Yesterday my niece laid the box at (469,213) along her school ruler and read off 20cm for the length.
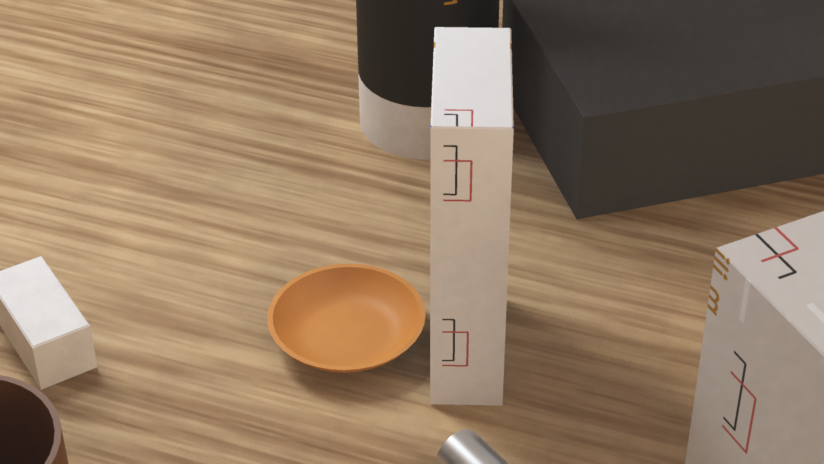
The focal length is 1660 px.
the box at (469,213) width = 4cm
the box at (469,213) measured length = 20cm
